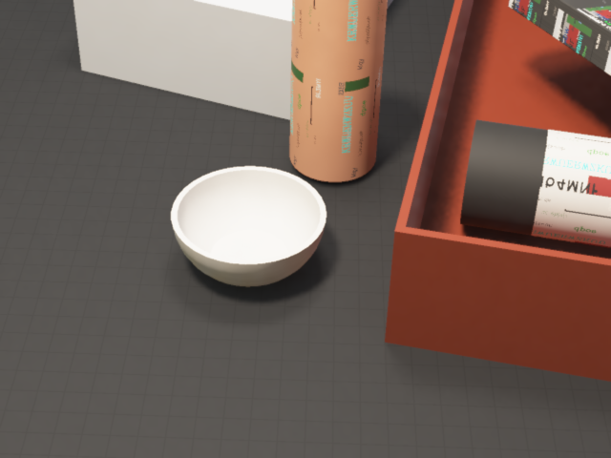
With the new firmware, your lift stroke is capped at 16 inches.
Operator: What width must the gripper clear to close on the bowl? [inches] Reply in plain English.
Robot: Looks like 3.2 inches.
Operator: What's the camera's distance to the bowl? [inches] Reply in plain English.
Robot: Around 26.3 inches.
